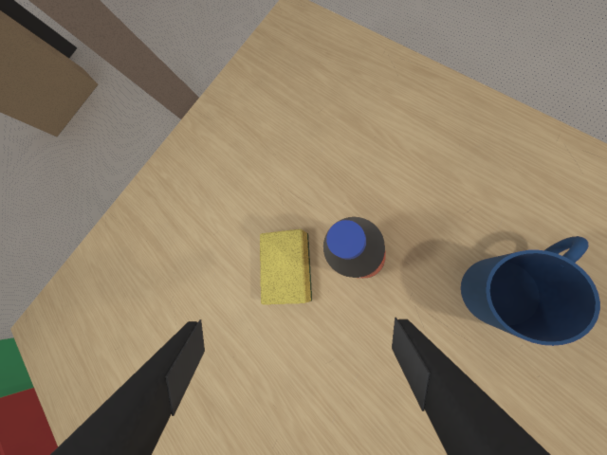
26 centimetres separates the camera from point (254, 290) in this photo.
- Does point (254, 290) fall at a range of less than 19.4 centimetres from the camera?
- nope
